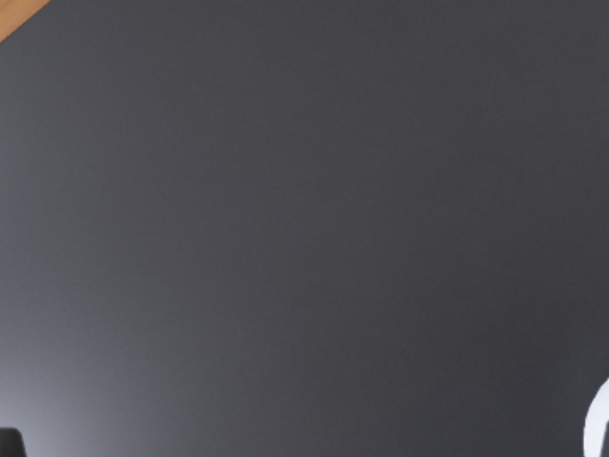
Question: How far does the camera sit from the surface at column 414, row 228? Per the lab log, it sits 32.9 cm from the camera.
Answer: 32.9 cm.

